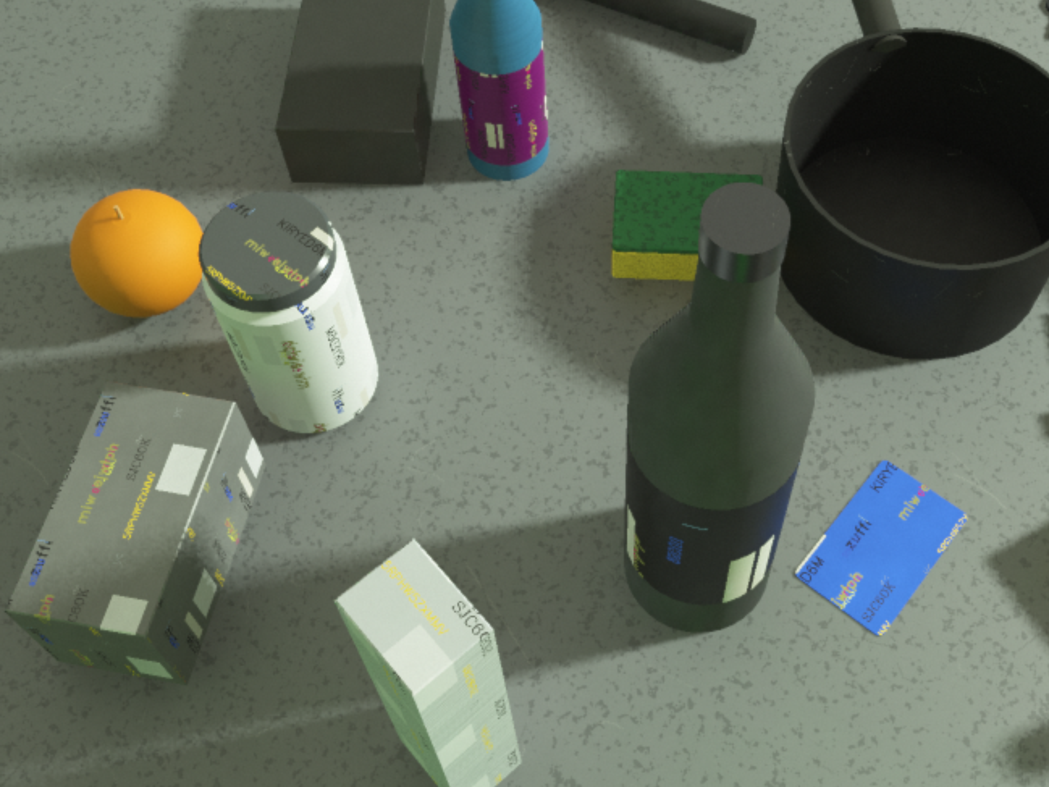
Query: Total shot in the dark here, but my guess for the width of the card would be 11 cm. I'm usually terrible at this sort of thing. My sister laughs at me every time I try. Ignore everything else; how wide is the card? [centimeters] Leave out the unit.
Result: 5.3
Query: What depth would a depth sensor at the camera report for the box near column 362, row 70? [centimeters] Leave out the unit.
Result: 81.9
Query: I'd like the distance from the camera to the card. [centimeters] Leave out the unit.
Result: 70.8
